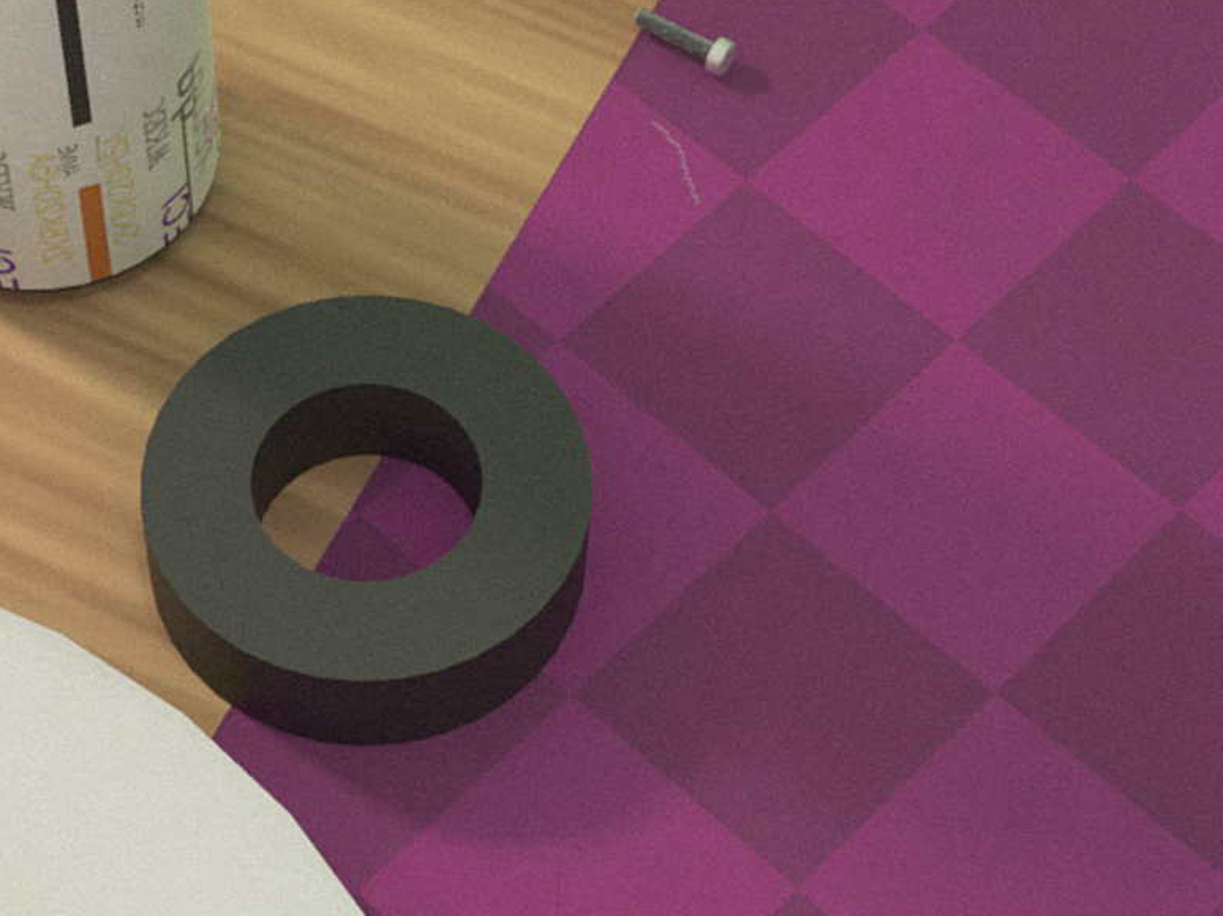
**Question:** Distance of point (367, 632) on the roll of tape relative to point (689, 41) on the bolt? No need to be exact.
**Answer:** 5 inches

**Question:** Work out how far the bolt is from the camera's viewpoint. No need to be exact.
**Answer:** 21 inches

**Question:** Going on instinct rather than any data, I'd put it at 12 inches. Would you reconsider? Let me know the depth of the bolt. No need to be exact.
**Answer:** 21 inches

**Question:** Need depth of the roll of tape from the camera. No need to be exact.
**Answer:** 18 inches

